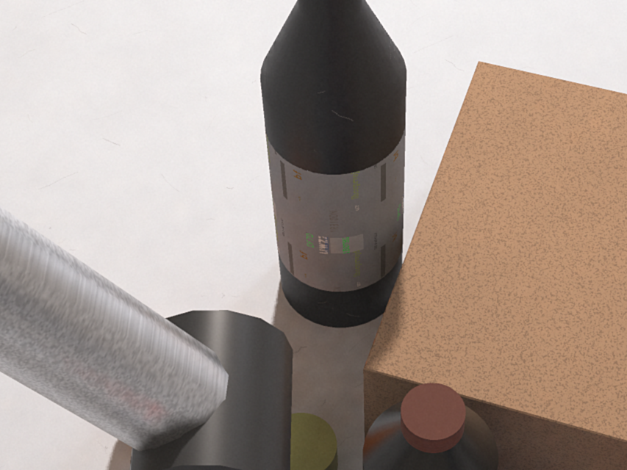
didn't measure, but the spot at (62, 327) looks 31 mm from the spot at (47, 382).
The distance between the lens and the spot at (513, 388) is 716 mm.
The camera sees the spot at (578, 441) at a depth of 712 mm.
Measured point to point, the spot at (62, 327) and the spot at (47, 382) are 26 mm apart.
